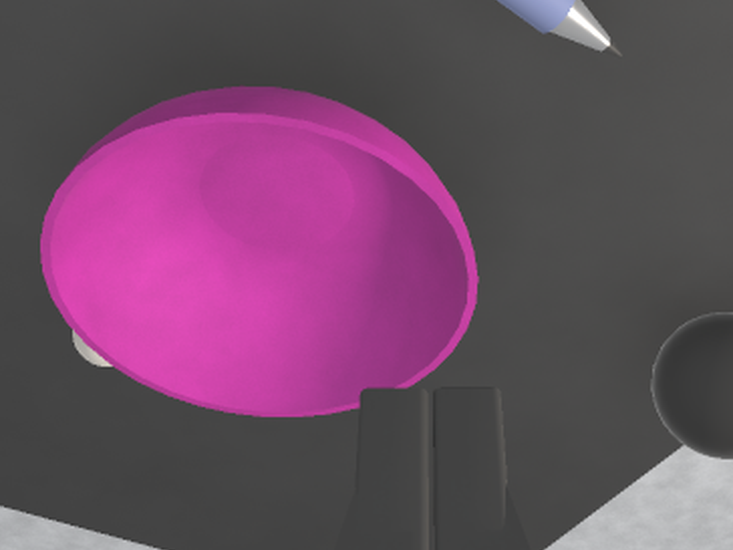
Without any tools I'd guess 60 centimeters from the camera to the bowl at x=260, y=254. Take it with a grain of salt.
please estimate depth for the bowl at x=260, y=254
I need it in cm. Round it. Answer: 38 centimeters.
